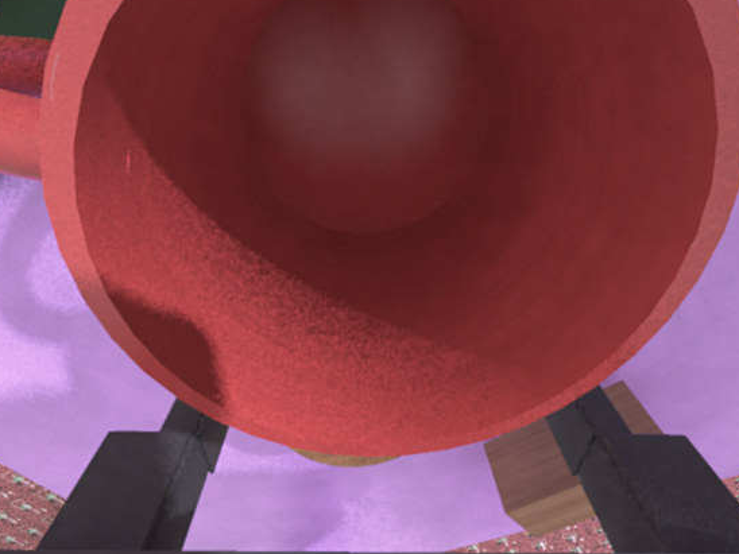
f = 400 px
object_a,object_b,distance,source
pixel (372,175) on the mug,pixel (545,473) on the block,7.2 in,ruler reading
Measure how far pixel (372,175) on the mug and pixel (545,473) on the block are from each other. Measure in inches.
7.2 in
